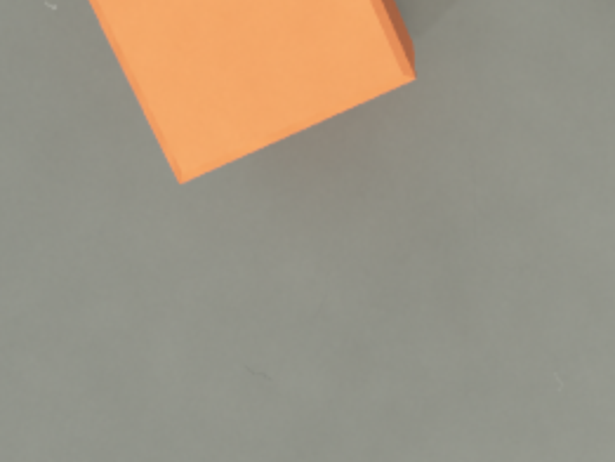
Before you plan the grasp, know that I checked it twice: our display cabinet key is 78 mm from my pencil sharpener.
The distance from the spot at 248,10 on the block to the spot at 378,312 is 77 mm.
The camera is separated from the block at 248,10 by 197 mm.
